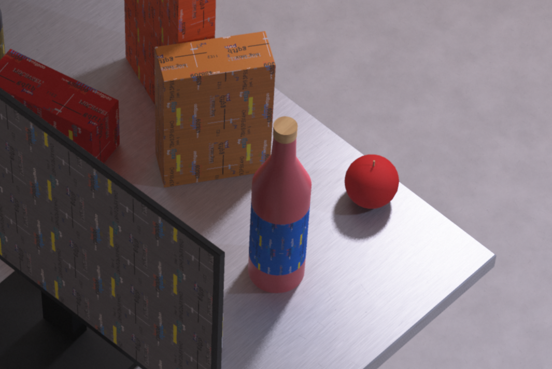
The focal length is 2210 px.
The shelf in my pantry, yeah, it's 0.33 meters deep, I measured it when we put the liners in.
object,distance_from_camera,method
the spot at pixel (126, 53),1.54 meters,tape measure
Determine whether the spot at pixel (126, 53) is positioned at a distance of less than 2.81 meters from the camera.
Yes
